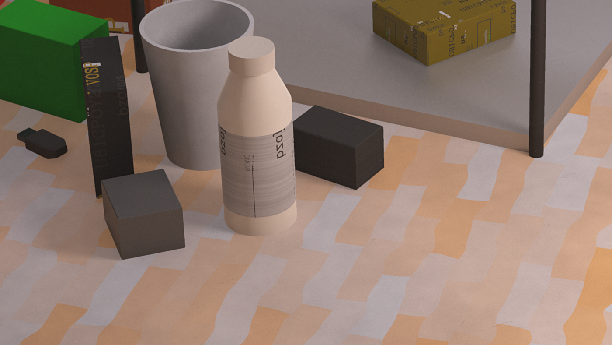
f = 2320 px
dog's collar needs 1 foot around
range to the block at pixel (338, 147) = 5 feet.
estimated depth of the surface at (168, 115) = 5 feet.
